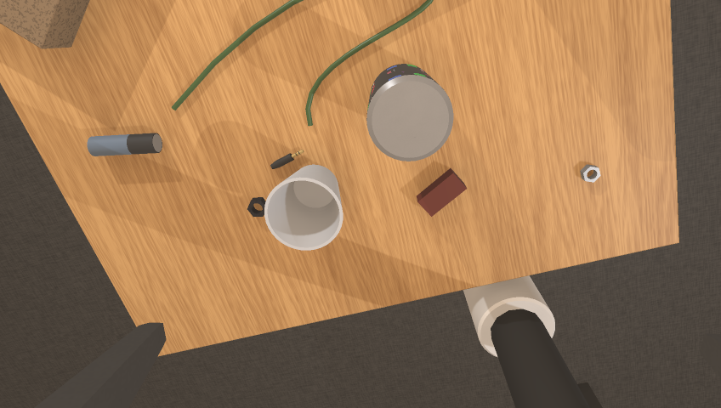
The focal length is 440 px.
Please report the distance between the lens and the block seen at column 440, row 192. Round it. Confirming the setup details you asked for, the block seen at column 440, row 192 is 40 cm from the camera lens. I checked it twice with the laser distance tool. 40 cm.
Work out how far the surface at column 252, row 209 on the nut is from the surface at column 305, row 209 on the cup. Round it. About 5 cm.
